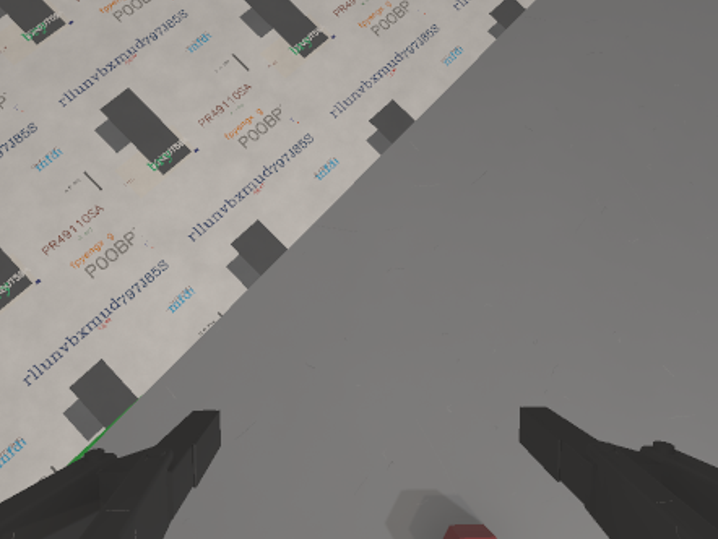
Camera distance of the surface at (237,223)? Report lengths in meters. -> The depth is 0.877 m.
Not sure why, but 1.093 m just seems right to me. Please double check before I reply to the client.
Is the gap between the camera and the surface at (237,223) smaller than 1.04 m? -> yes
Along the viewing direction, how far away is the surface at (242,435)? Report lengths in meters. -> Around 0.231 m.
